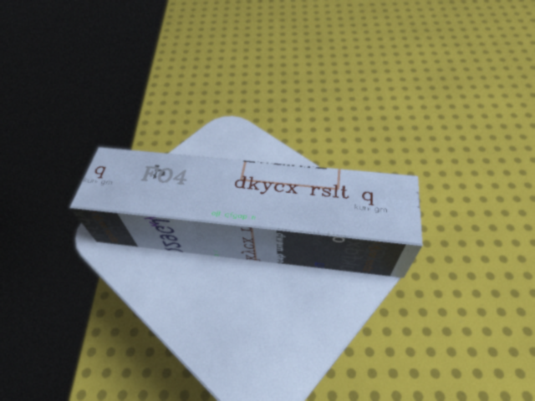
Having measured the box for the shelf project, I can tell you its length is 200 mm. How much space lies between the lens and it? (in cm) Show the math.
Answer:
Real size ≈ 20.0 cm (from the question)
Endpoints: (74, 196), (420, 227)
Size in the image = √((420 − 74)² + (227 − 196)²) = 347 px
Focal length ≈ 420 px
Depth = focal length × real size ÷ size in the image = 420 × 20.0 ÷ 347 = 24.2 cm
